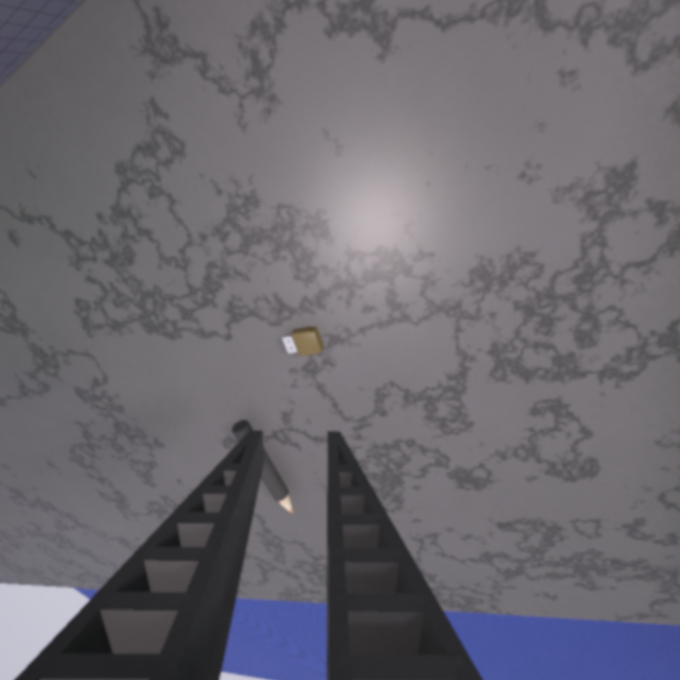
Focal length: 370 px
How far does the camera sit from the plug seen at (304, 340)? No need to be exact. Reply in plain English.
Around 28 cm.
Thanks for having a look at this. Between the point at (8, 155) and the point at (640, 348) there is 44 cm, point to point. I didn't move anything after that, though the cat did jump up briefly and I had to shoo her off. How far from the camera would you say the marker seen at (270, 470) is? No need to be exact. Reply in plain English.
37 cm from the camera.
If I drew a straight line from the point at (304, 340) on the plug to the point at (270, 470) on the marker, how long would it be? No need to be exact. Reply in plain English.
Straight line: 17 cm.
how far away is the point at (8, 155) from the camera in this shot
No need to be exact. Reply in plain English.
That's 26 cm.
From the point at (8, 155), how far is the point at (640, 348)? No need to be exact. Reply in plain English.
I get 44 cm.
